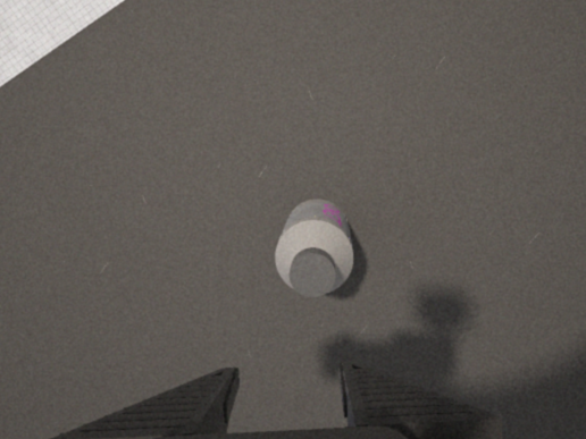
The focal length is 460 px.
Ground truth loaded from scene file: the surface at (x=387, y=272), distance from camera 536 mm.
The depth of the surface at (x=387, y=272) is 536 mm.
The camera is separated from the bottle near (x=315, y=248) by 392 mm.
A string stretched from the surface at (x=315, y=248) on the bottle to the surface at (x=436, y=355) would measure 263 mm.
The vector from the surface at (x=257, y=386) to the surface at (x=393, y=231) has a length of 255 mm.
